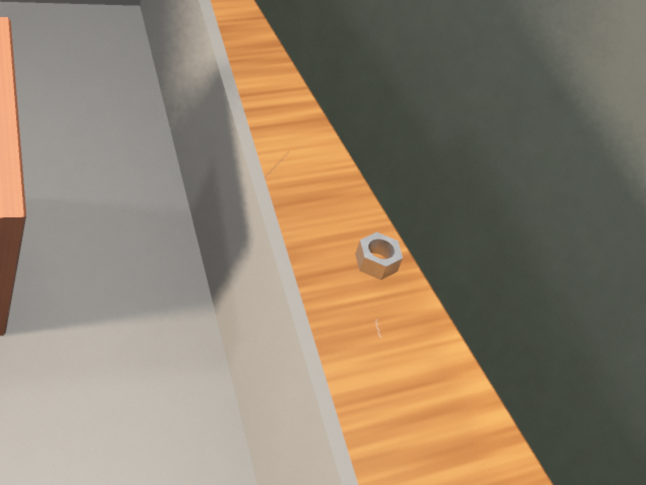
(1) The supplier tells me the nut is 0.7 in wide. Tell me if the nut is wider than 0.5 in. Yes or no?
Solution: yes
